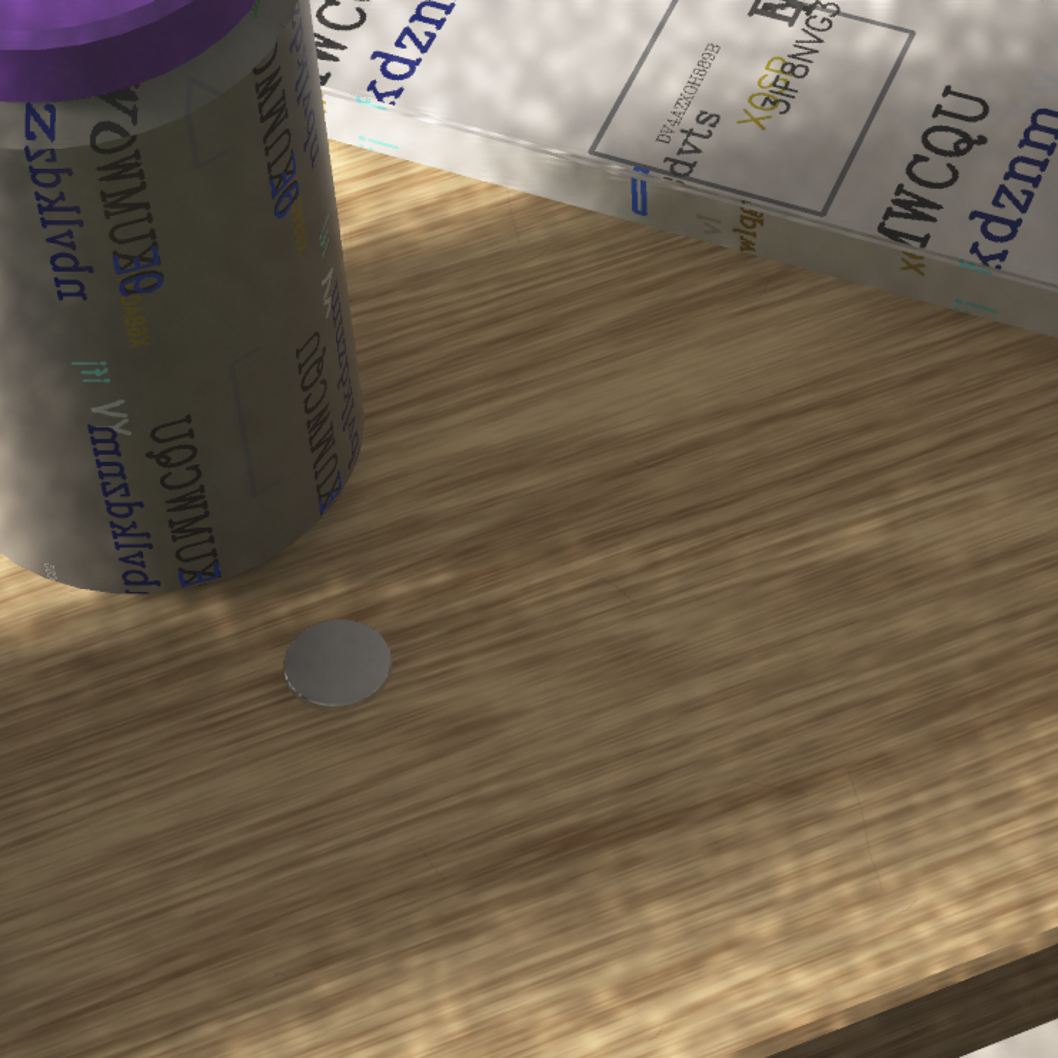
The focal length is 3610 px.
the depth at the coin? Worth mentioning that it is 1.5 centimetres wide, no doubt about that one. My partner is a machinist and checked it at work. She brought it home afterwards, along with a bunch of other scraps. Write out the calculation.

Actual size = 1.5 cm (your figure)
Opposite edges: (283, 665), (391, 665)
Size in the image = 391 − 283 = 108 px
Depth = focal length × actual size ÷ size in the image = 3610 × 1.5 ÷ 108 = 50.1 cm
